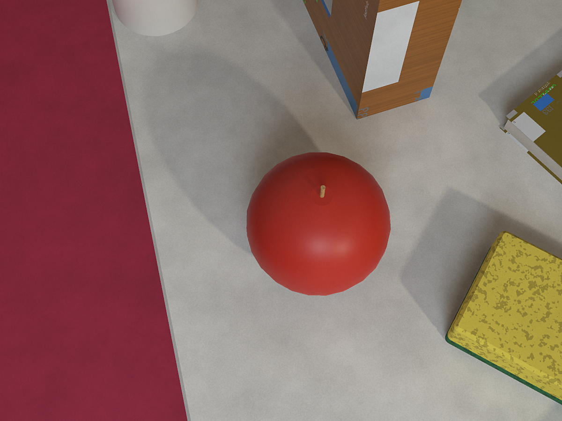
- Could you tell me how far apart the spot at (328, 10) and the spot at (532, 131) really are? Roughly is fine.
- 15 centimetres
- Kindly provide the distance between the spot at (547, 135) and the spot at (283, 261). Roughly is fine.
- 20 centimetres
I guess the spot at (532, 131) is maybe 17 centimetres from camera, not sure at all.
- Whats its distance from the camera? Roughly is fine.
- 52 centimetres
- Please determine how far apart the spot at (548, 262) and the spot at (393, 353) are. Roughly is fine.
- 11 centimetres
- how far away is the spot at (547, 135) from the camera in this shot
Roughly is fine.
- 52 centimetres
